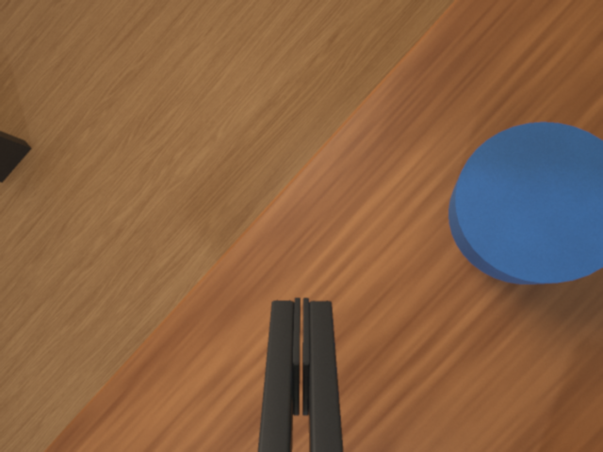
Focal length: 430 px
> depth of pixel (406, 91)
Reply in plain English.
Somewhere near 19 cm.
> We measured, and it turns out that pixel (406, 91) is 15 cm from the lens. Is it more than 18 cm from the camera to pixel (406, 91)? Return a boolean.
False
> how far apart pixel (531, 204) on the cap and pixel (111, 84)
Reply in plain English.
Straight line: 120 cm.
